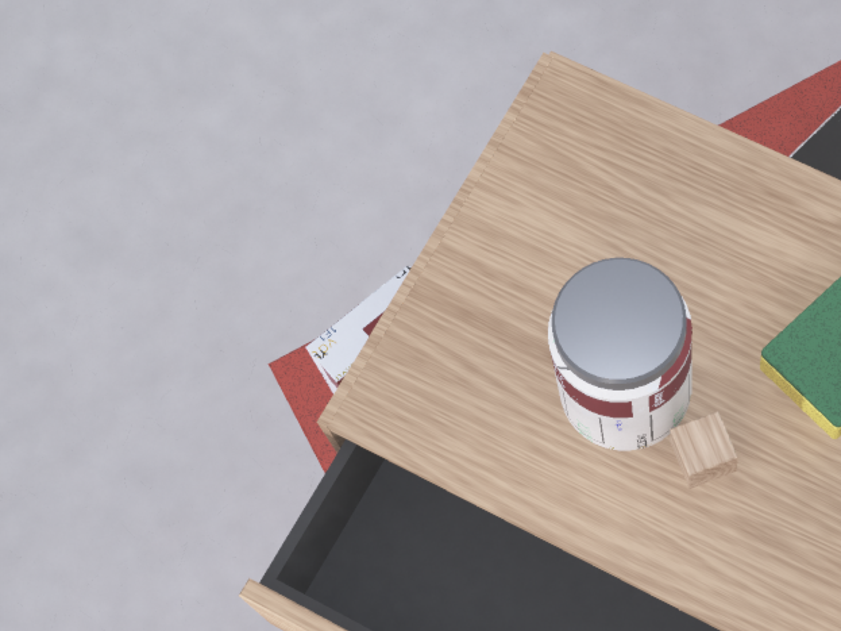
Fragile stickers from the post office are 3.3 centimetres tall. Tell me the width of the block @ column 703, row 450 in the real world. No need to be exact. about 3 centimetres
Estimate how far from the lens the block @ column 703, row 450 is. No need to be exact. about 102 centimetres
